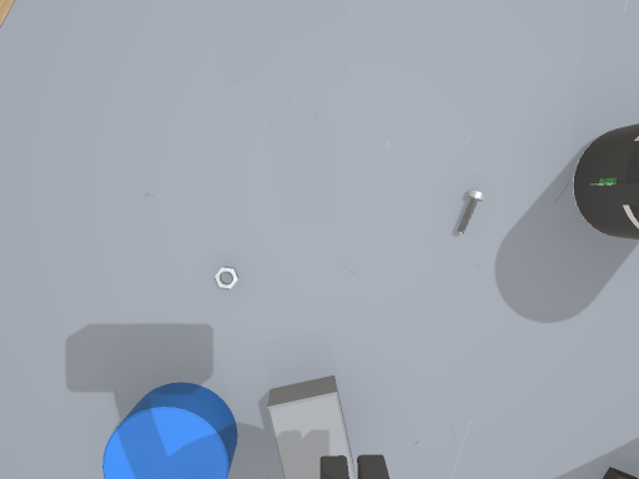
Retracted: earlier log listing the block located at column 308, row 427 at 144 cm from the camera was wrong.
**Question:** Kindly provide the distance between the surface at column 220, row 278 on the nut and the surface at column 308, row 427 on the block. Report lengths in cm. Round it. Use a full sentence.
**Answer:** Going straight from the surface at column 220, row 278 on the nut to the surface at column 308, row 427 on the block covers 8 cm.

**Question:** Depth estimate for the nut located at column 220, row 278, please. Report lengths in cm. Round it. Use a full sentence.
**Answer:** The camera sees the nut located at column 220, row 278 at a depth of 21 cm.

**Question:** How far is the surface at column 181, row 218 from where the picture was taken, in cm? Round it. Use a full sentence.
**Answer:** The camera is separated from the surface at column 181, row 218 by 21 cm.

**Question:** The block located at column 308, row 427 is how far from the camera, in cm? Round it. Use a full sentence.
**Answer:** The range from the camera to the block located at column 308, row 427 is 20 cm.

